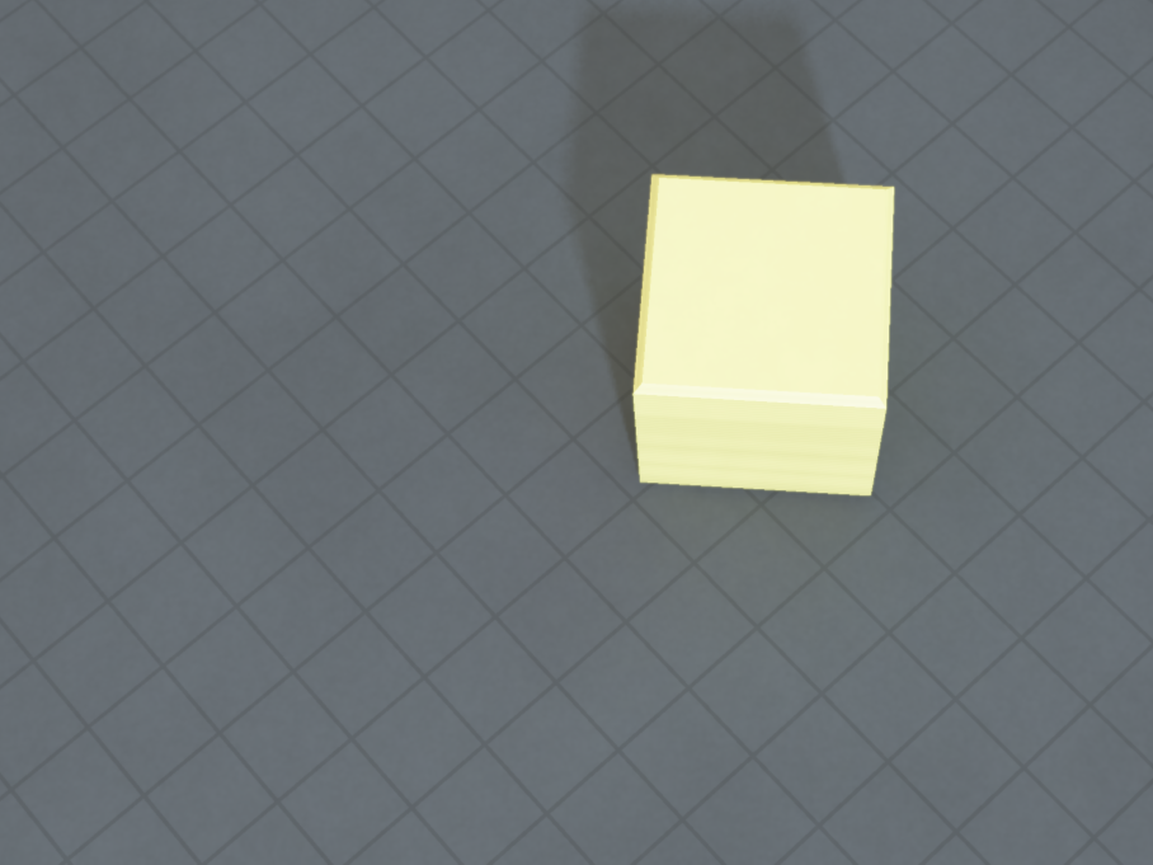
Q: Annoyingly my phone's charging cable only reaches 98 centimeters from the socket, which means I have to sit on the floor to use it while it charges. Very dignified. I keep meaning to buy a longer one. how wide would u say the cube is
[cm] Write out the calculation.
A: Distance ≈ 23.7 cm
Endpoints: (639, 327), (888, 341)
Size in pixels = √((888 - 639)² + (341 - 327)²) = 249 px
Focal length ≈ 2190 px
Real size = distance × size in pixels / focal length = 23.7 × 249 / 2190 = 2.7 cm
